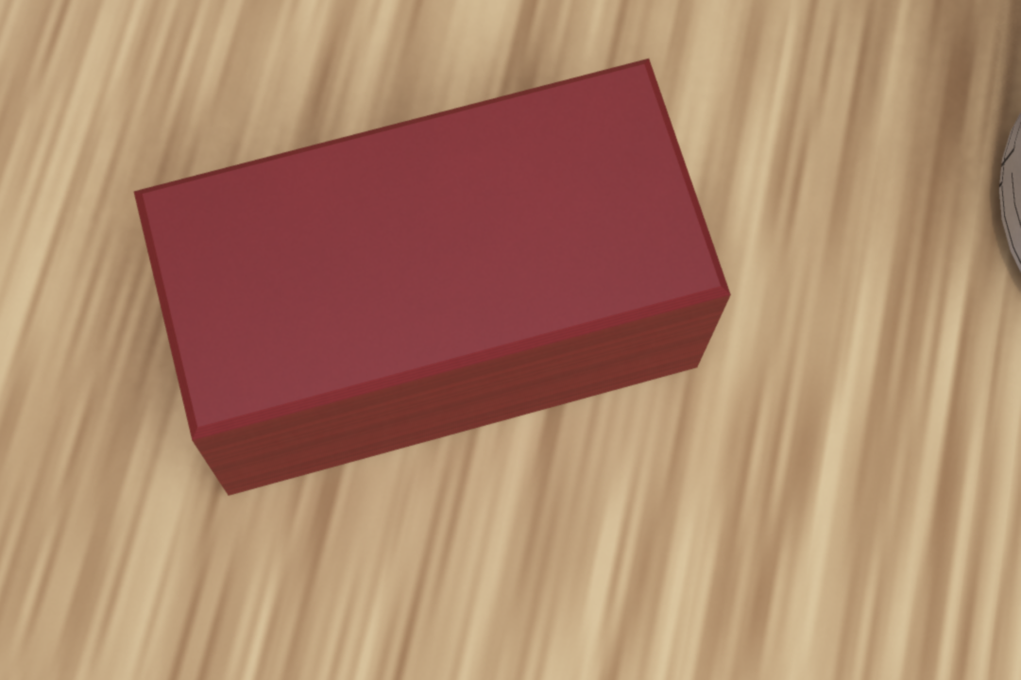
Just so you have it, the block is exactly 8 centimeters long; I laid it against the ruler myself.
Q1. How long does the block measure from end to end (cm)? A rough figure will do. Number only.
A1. 8

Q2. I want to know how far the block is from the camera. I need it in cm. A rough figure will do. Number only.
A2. 25

